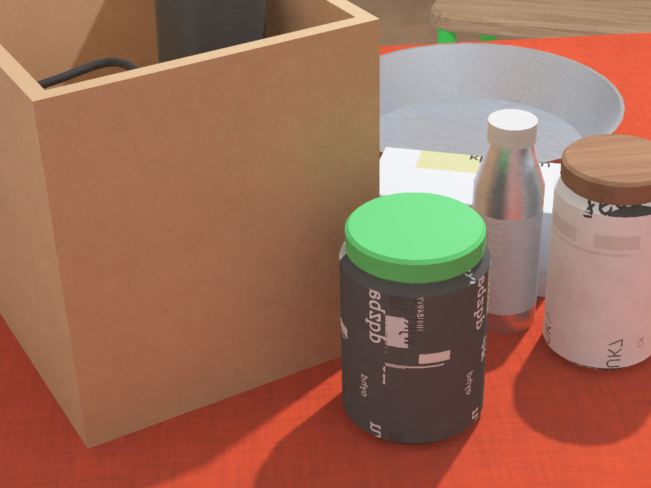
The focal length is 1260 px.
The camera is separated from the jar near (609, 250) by 73 centimetres.
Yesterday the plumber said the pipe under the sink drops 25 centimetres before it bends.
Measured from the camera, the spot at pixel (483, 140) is 104.9 centimetres away.
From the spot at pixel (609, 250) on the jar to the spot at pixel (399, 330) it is 14.2 centimetres.
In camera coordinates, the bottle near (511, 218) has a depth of 77.2 centimetres.
